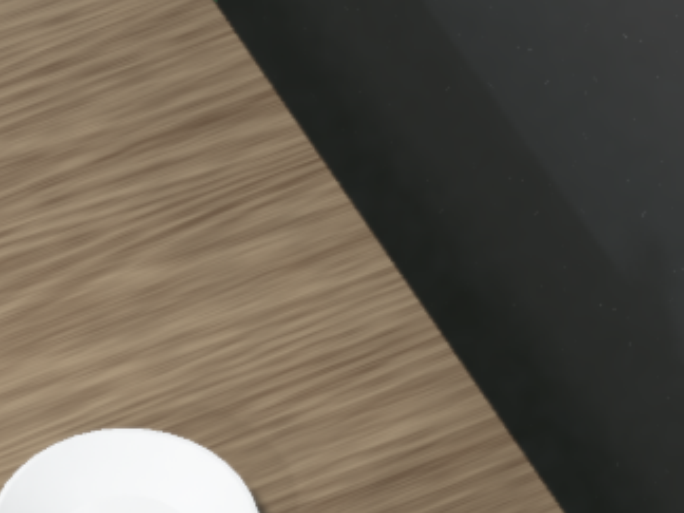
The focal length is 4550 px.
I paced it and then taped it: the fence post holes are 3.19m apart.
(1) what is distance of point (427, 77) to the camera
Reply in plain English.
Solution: 3.02m.
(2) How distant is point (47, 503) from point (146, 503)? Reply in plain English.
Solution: 0.06m
